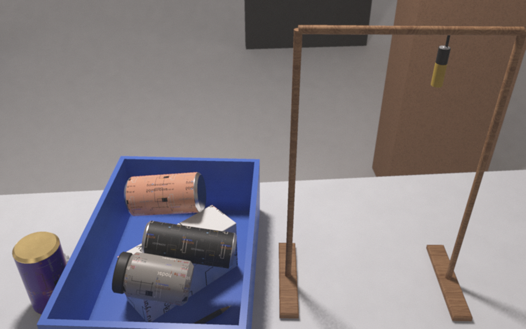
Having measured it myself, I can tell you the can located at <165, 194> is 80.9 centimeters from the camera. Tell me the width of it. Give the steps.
Distance ~ 80.9 cm (as stated)
Edge pixels: (163, 174), (166, 214)
Size in pixels = sqrt((166 - 163)**2 + (214 - 174)**2) = 40 px
Focal length ~ 500 px
Physical size = distance * size in pixels / focal length = 80.9 * 40 / 500 = 6.5 cm
